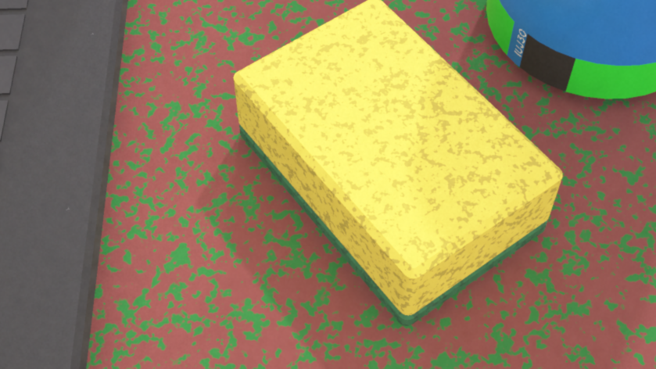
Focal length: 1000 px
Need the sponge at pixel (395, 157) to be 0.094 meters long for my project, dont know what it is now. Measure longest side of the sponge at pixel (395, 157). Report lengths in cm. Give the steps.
Distance ≈ 30.6 cm
Opposite edges: (302, 36), (495, 264)
Apparent size = √((495 − 302)² + (264 − 36)²) = 299 px
Actual size = distance × apparent size ÷ focal length = 30.6 × 299 ÷ 1000 = 9.1 cm
